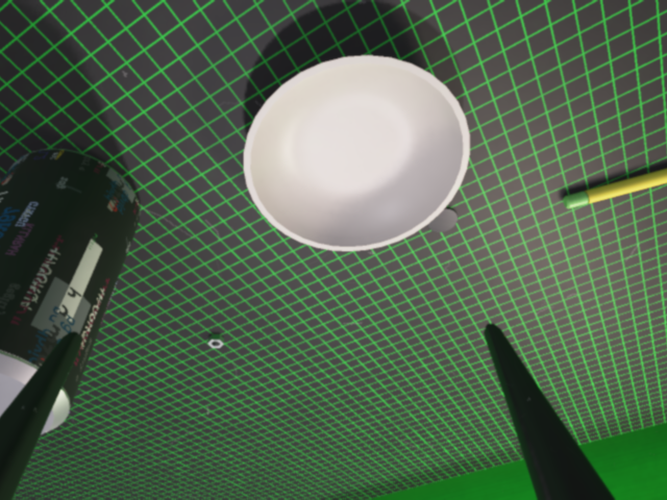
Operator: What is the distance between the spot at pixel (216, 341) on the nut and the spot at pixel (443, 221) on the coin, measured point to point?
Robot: 18 centimetres
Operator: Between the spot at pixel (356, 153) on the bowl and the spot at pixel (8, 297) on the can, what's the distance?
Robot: 16.2 centimetres
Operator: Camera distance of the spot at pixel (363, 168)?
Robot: 24.5 centimetres
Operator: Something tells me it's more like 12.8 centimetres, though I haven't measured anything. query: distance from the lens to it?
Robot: 24.5 centimetres
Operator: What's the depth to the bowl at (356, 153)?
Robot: 23.8 centimetres
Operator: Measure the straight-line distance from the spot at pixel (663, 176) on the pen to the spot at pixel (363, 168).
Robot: 16.5 centimetres
